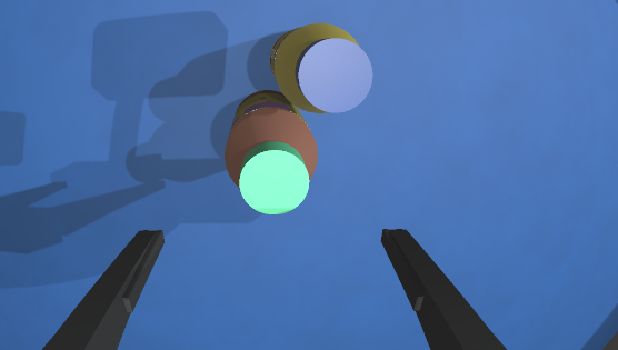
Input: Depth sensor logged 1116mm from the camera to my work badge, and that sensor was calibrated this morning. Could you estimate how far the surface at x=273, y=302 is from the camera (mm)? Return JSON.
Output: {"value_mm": 319}
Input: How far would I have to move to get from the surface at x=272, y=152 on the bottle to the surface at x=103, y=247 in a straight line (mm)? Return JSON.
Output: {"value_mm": 223}
